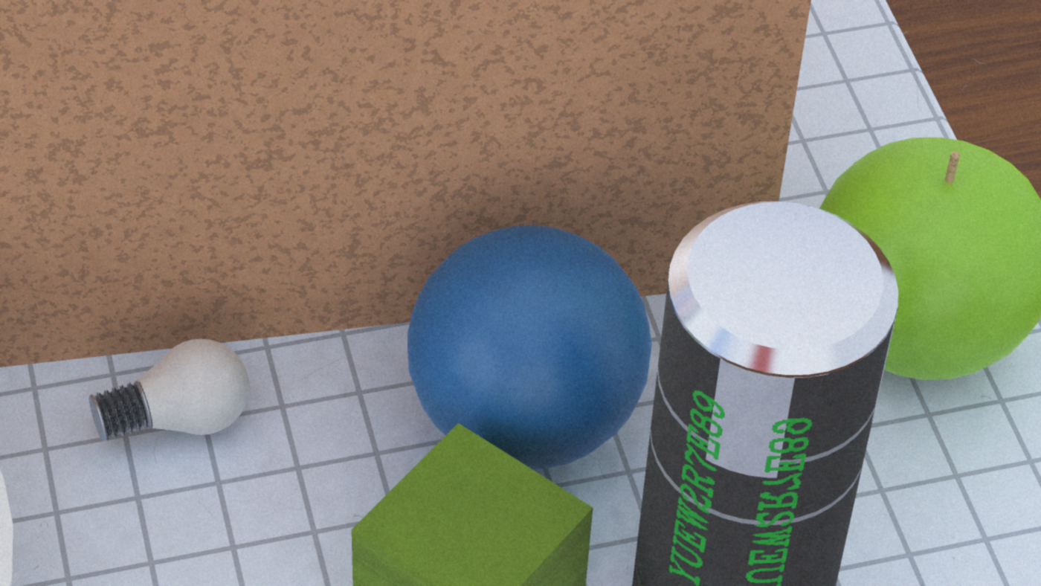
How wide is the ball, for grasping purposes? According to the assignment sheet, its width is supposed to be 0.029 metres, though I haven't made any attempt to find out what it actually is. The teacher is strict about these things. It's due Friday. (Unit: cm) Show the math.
Distance from the camera ≈ 69.5 cm
Endpoints: (417, 298), (644, 386)
Size in pixels = √((644 - 417)² + (386 - 298)²) = 243 px
Focal length ≈ 2590 px
Actual size = distance from the camera · size in pixels / focal length = 69.5 · 243 / 2590 = 6.5 cm
